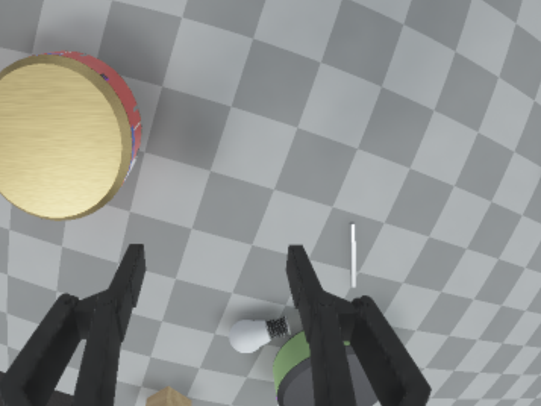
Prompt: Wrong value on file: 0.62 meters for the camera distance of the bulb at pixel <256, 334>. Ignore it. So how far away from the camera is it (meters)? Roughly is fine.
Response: 0.25 meters

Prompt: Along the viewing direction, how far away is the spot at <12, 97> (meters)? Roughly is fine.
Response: 0.15 meters

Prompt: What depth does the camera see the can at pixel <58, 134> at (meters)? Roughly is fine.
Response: 0.16 meters

